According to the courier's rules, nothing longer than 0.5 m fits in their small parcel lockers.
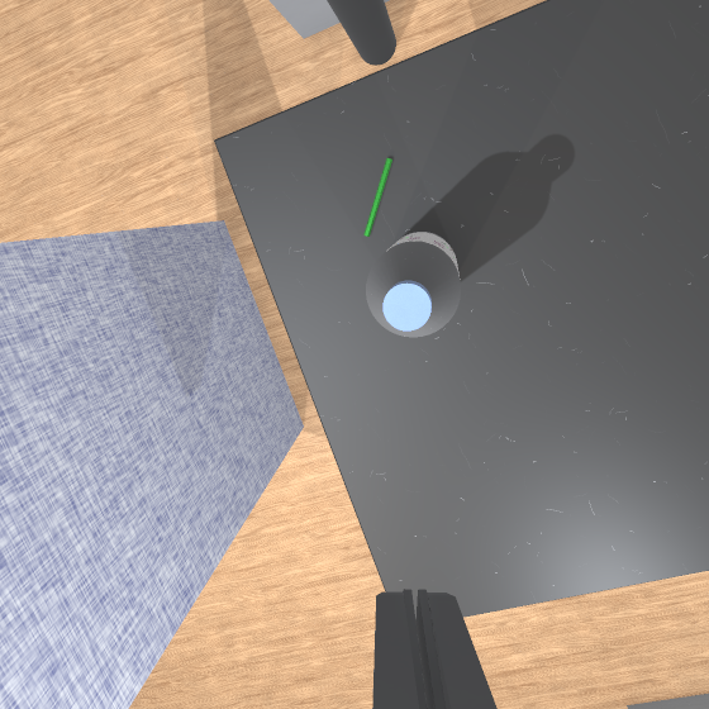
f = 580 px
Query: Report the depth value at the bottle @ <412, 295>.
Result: 0.358 m
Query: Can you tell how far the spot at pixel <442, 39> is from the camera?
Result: 1.324 m
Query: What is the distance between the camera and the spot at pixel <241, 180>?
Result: 0.572 m
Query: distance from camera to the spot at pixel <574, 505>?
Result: 0.606 m
